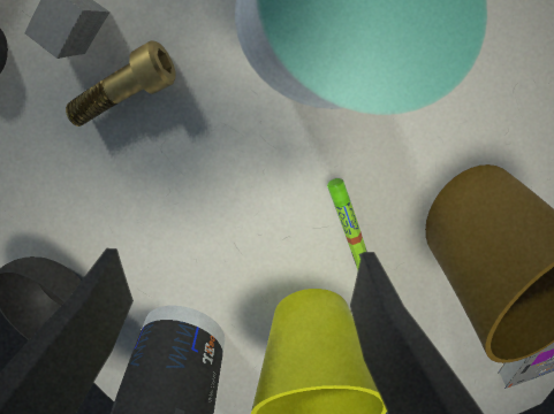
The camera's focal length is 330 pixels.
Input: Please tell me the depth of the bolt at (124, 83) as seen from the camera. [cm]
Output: 13.6
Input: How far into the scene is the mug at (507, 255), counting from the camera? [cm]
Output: 11.9
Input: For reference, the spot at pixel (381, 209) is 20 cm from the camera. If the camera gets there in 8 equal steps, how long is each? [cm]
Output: 2.5
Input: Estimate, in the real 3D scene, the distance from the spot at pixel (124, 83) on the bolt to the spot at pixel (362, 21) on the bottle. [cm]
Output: 14.3
